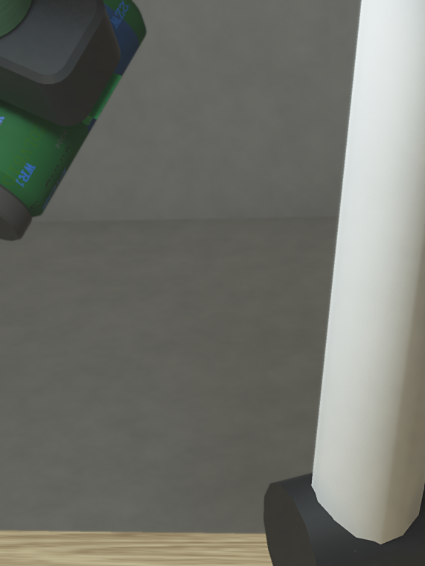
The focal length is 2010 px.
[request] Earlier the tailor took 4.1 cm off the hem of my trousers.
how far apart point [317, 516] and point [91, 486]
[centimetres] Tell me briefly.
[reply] Looks like 206.7 centimeters.
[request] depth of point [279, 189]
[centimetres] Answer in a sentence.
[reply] The camera is 363.7 centimeters from point [279, 189].
